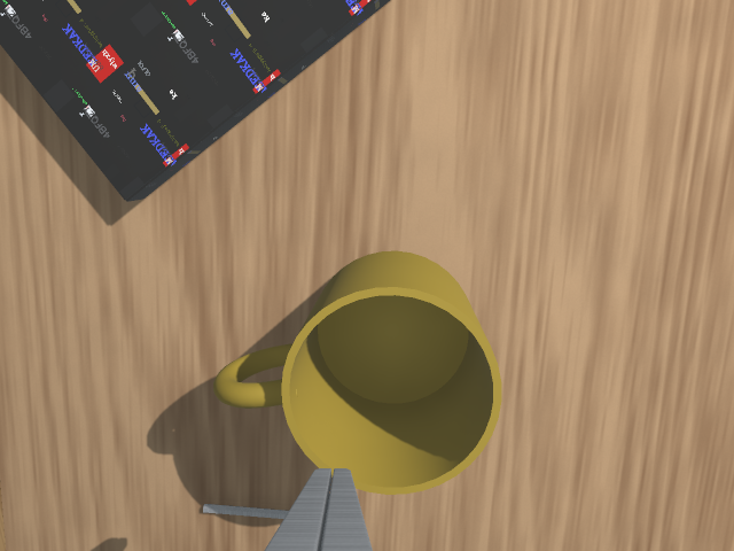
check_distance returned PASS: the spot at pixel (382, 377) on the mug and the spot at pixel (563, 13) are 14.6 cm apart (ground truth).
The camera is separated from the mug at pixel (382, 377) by 23 cm.
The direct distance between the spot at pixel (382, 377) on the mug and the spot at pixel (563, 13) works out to 14.6 cm.
